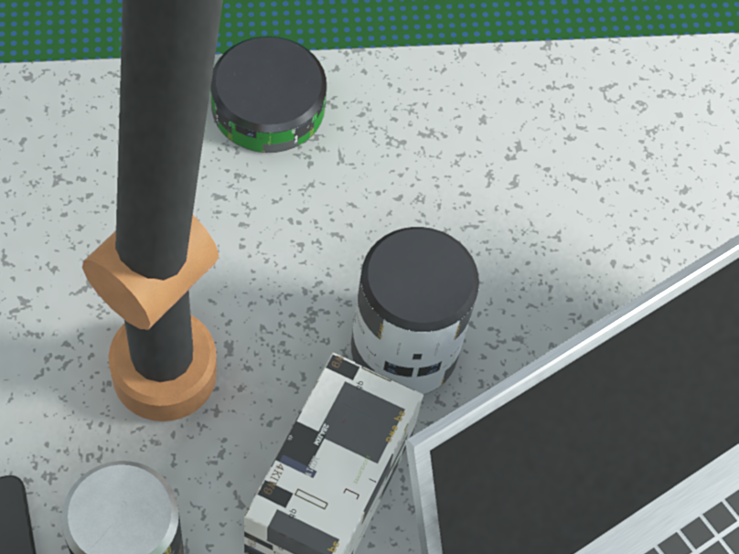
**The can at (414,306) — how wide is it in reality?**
7.2 centimeters.

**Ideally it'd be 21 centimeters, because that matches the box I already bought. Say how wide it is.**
7.2 centimeters.

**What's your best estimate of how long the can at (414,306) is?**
10.5 centimeters.

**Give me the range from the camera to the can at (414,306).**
91.3 centimeters.

